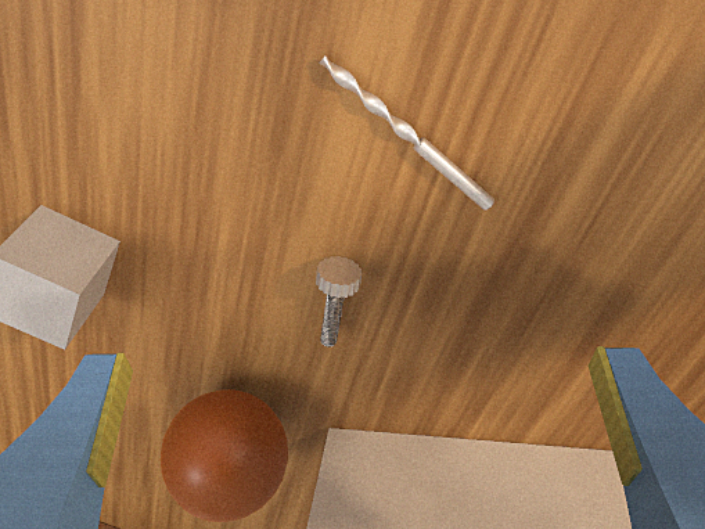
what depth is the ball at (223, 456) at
About 18.6 centimetres.
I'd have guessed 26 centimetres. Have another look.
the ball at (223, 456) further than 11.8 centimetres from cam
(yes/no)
Yes.
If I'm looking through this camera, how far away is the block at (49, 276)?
About 16.5 centimetres.
